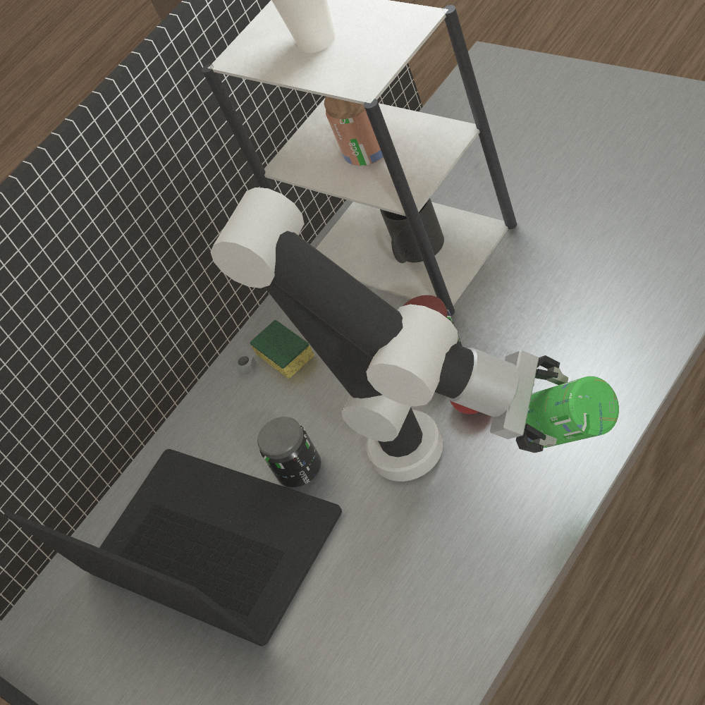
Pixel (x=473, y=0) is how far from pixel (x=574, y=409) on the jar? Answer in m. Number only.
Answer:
2.85
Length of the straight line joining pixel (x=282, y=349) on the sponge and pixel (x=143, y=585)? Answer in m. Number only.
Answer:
0.5
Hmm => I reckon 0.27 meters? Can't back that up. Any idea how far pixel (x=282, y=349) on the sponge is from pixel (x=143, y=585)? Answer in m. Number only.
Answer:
0.5
